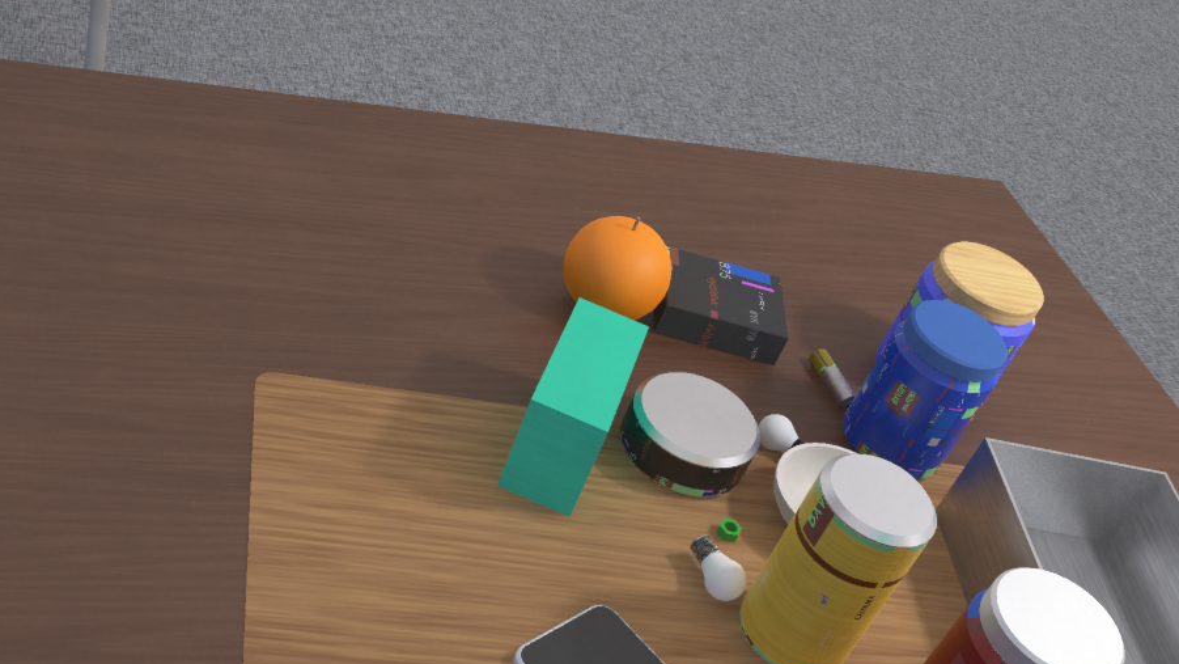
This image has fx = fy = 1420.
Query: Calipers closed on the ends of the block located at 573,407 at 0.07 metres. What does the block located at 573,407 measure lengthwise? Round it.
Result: 0.07 metres
